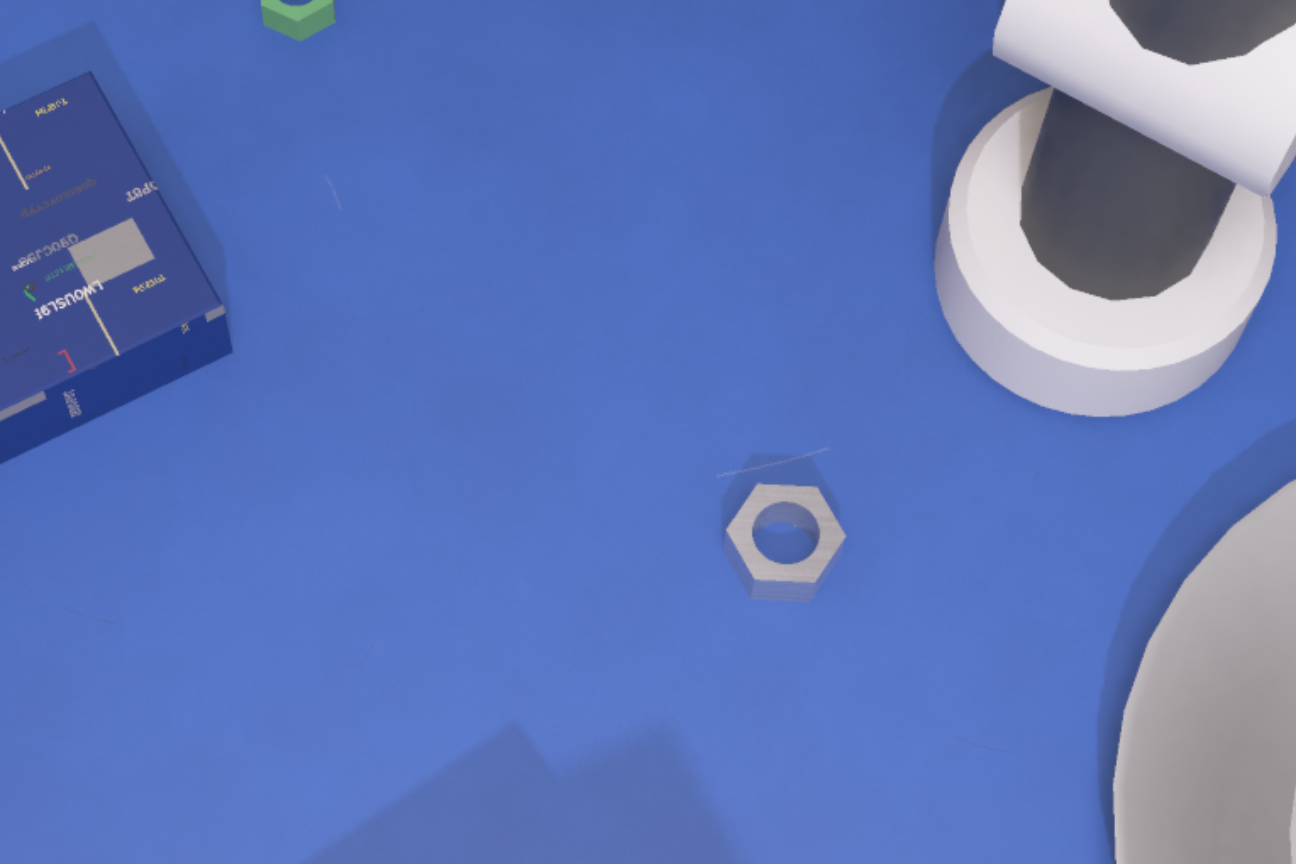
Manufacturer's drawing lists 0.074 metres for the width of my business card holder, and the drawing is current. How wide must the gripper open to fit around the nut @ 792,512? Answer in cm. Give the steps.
Depth ≈ 72.4 cm
Edge pixels: (724, 542), (842, 542)
Span in pixels = 842 − 724 = 118 px
Focal length ≈ 2940 px
Physical span = depth × span in pixels ÷ focal length = 72.4 × 118 ÷ 2940 = 2.9 cm
